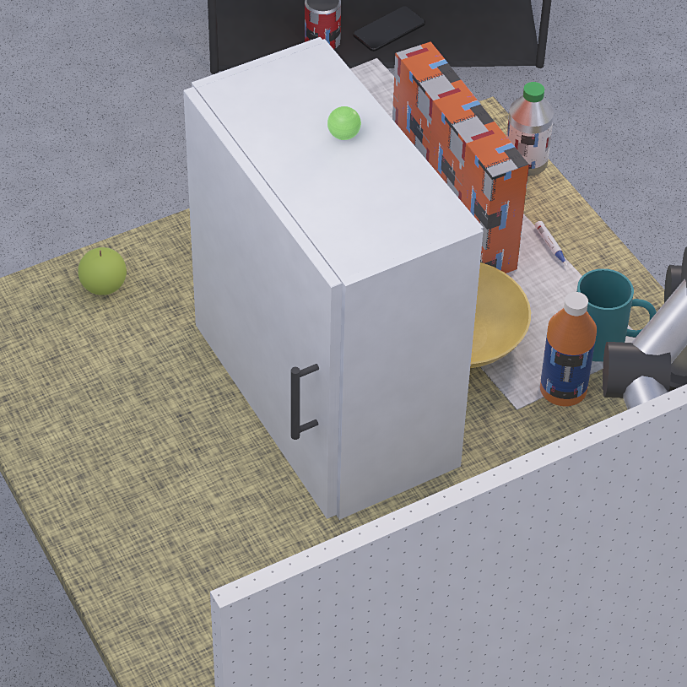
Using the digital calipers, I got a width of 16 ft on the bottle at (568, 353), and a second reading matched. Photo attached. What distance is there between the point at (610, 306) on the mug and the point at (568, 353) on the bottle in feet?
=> 0.6 ft
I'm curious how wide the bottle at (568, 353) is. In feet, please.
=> It looks closer to 0.2 ft, so I'd double-check that 16 ft.
